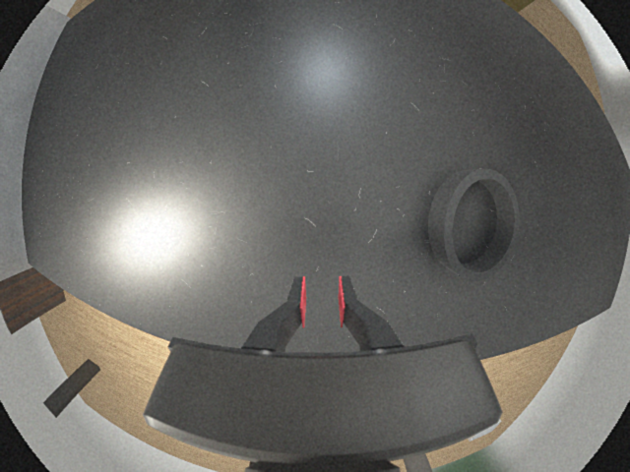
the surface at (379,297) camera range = 17.2 centimetres.
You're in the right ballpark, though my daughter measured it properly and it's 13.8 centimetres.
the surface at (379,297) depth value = 13.8 centimetres.
